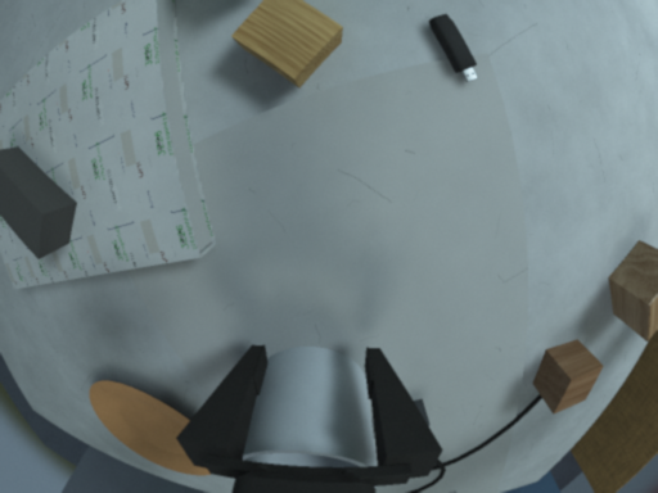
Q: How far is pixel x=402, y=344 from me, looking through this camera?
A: 19.1 centimeters
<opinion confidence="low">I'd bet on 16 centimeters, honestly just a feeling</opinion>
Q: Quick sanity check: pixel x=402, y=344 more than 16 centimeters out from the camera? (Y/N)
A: Y
